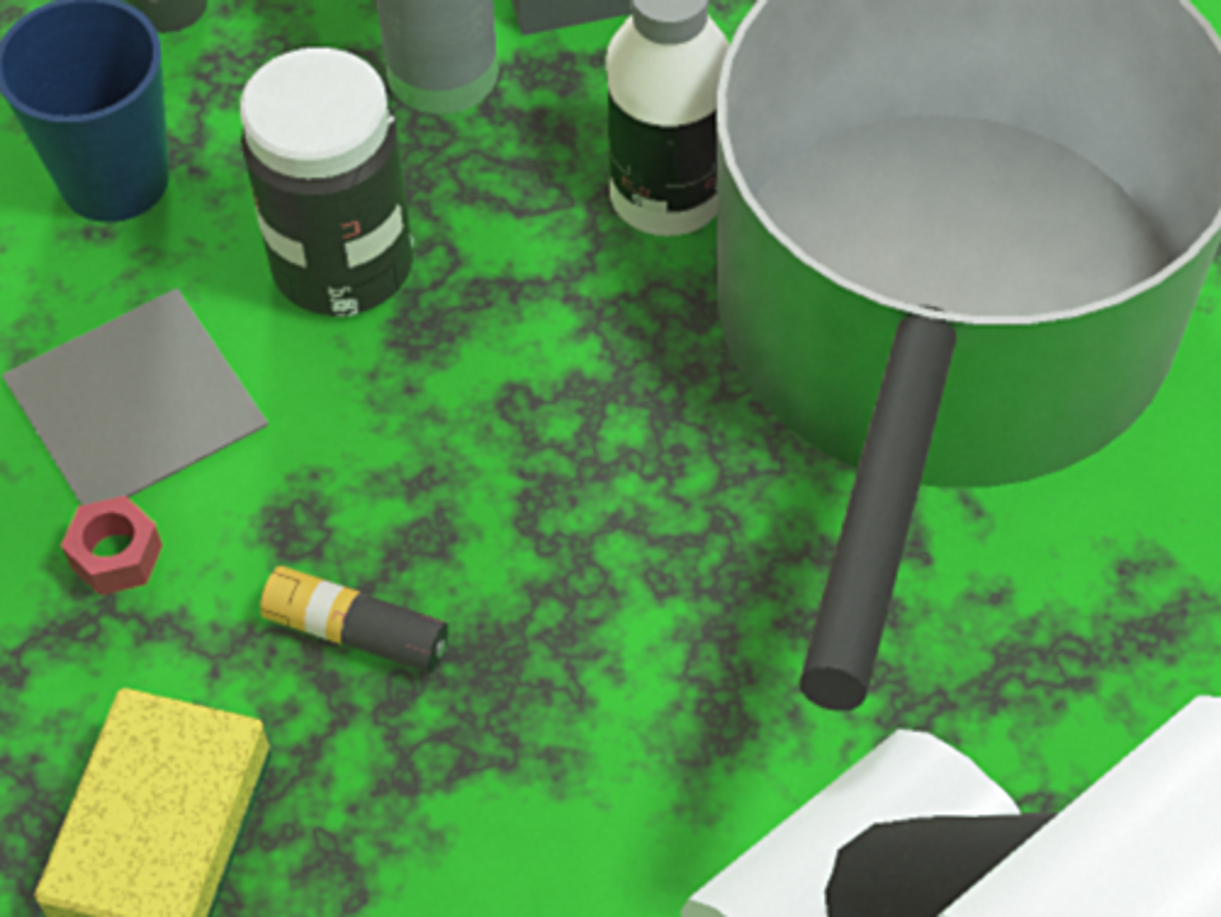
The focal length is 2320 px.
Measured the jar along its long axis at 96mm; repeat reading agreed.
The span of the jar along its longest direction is 96mm.
